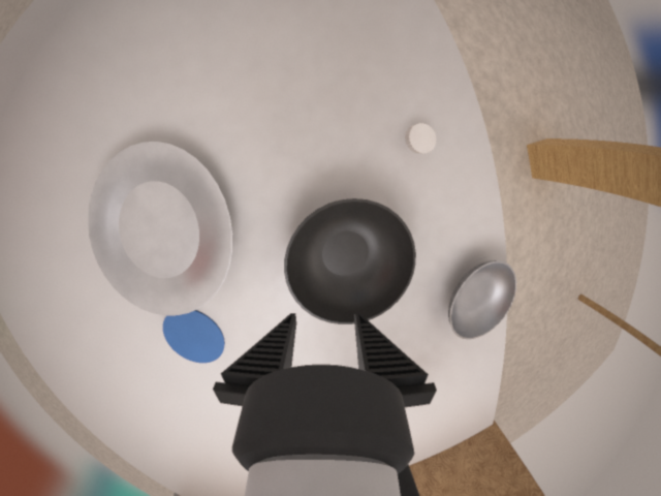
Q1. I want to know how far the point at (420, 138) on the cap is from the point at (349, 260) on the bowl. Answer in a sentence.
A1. In the real scene, the point at (420, 138) on the cap and the point at (349, 260) on the bowl are separated by 17.6 centimetres, point to point.

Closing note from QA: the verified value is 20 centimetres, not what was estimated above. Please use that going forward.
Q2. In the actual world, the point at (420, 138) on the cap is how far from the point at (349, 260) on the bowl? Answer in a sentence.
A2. The direct distance between the point at (420, 138) on the cap and the point at (349, 260) on the bowl works out to 20 centimetres.

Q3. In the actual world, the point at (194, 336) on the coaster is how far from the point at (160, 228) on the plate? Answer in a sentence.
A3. From the point at (194, 336) on the coaster to the point at (160, 228) on the plate it is 18.7 centimetres.

